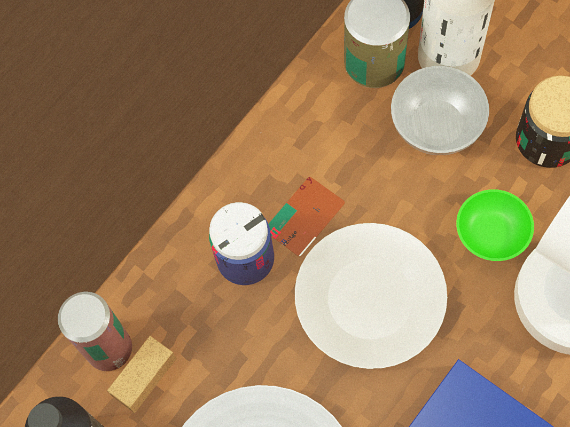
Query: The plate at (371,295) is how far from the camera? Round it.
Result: The range from the camera to the plate at (371,295) is 122 centimeters.
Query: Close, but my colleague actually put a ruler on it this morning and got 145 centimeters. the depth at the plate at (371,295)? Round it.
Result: The plate at (371,295) sits 145 centimeters from the camera.
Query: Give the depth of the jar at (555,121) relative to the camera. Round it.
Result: The distance from the camera to the jar at (555,121) is 141 centimeters.
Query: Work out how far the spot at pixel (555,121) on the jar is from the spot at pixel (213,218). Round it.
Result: The 3D distance between the spot at pixel (555,121) on the jar and the spot at pixel (213,218) comes to 46 centimeters.
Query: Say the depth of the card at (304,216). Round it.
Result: The distance between the lens and the card at (304,216) is 150 centimeters.
